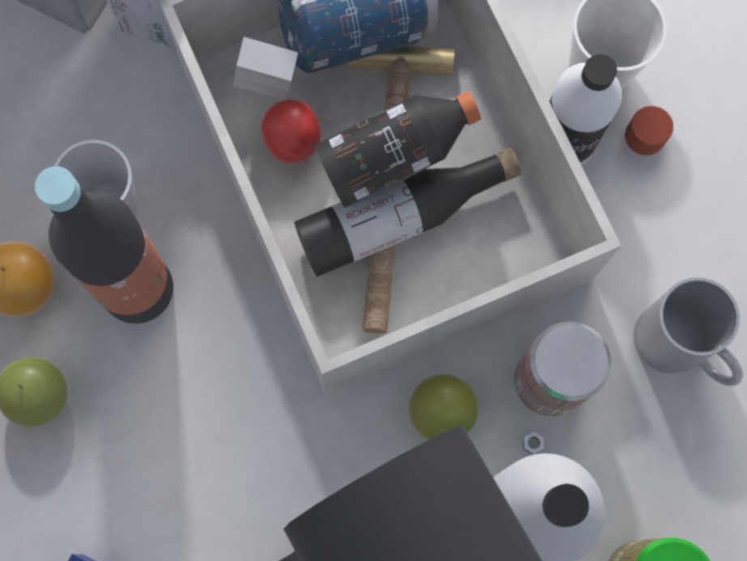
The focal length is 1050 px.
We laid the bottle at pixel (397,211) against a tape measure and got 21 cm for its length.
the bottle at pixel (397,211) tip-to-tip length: 21 cm
